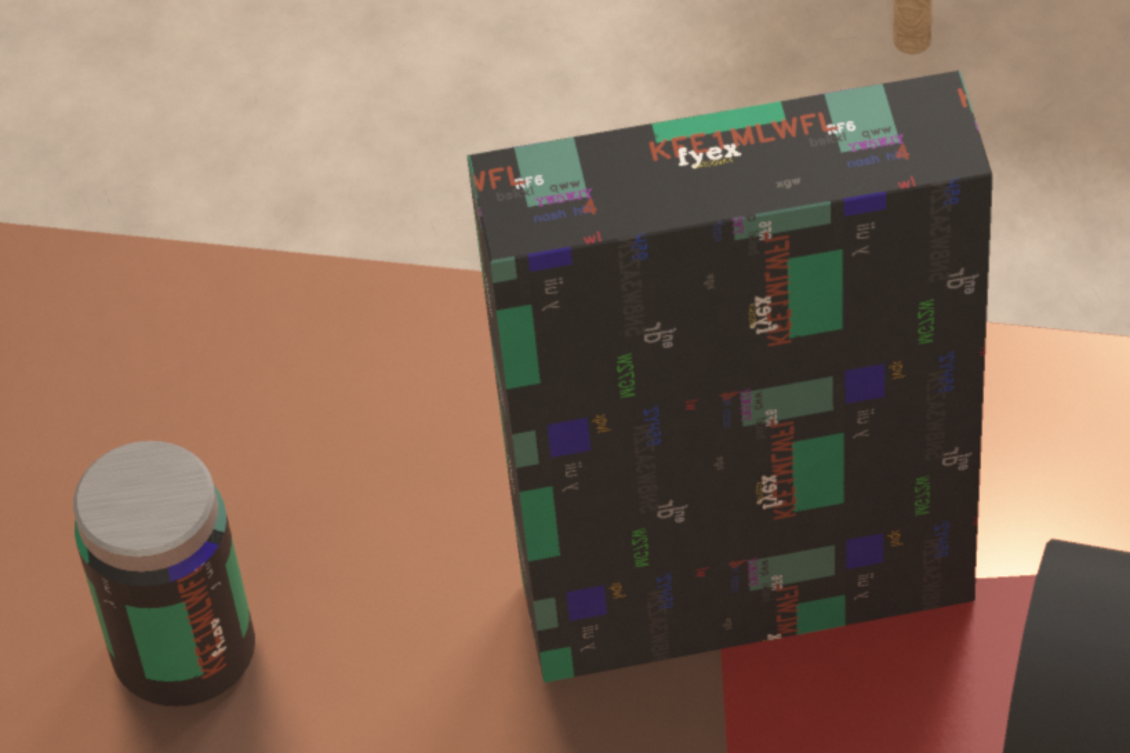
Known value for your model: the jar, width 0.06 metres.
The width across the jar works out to 0.06 metres.
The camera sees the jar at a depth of 1.63 metres.
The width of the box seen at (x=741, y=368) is 0.19 metres.
